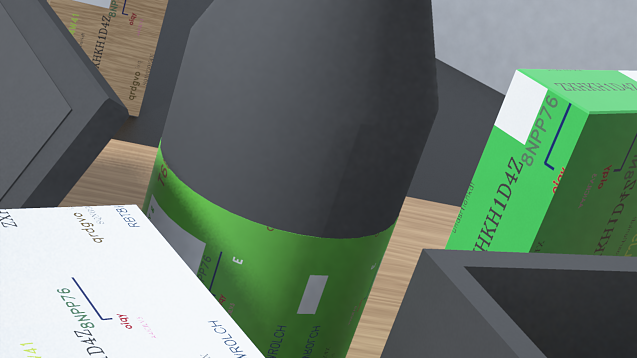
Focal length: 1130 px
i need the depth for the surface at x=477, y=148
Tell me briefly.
Looks like 128.4 in.
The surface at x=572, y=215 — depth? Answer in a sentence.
The surface at x=572, y=215 sits about 17.5 in away.
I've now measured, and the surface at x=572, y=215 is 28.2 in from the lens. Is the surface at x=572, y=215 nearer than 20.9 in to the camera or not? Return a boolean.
False
